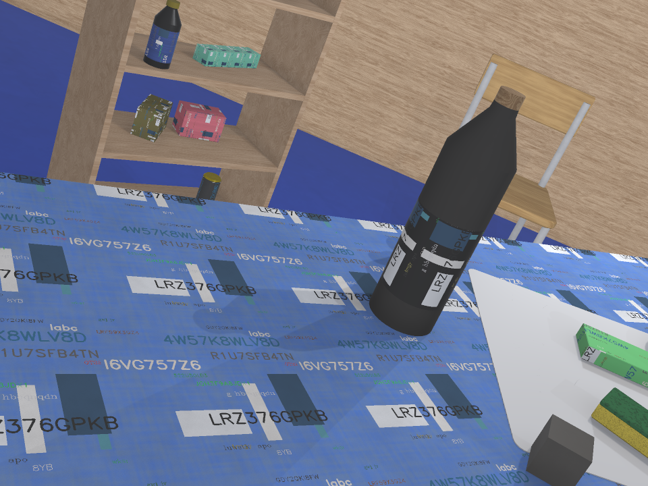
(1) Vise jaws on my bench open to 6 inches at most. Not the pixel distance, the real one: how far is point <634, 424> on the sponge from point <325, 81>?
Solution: 124.2 inches
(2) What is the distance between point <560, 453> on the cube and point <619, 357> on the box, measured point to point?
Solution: 13.2 inches
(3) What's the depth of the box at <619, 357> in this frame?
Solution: 40.8 inches
